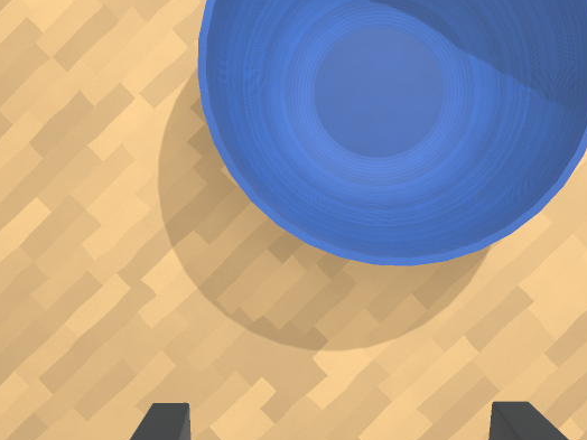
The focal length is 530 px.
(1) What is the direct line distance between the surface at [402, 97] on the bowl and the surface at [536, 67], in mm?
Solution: 54
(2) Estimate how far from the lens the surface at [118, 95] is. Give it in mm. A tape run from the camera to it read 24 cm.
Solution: 240
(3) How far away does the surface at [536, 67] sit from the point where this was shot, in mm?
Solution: 217
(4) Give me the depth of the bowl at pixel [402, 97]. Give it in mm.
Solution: 237
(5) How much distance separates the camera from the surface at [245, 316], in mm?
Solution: 242
